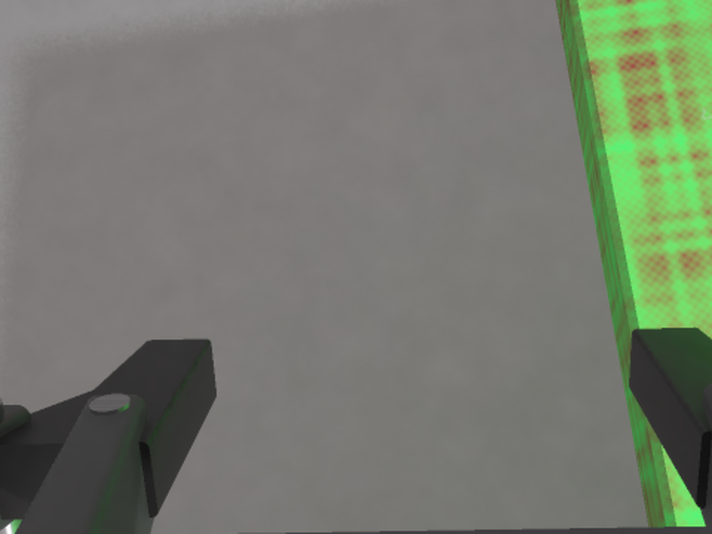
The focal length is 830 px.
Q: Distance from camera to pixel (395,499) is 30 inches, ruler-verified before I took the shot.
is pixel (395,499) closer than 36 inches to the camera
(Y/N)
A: Y.
